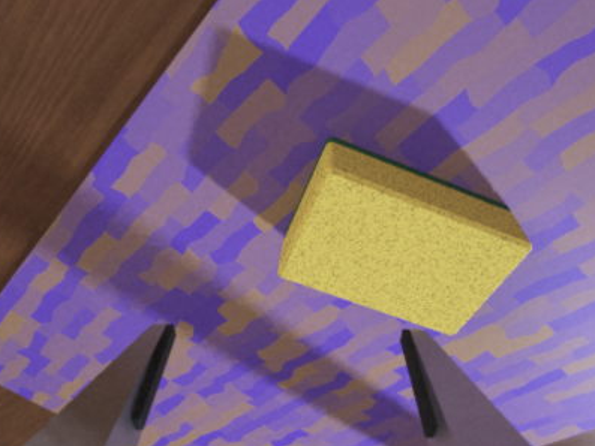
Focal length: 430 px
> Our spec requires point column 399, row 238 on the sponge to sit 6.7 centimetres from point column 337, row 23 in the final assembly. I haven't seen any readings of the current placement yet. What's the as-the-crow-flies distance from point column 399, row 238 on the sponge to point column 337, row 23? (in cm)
Approximately 9.2cm
